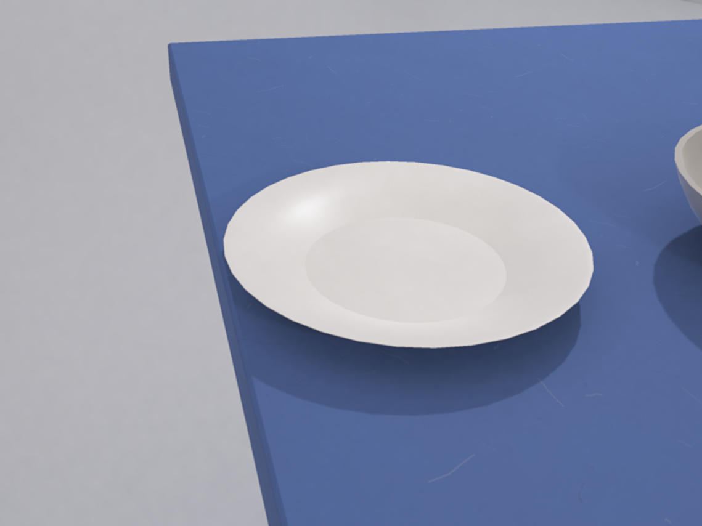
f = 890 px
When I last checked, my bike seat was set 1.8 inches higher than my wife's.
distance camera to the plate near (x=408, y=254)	15.5 inches.
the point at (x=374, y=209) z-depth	16.7 inches.
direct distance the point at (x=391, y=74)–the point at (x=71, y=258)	44.2 inches.
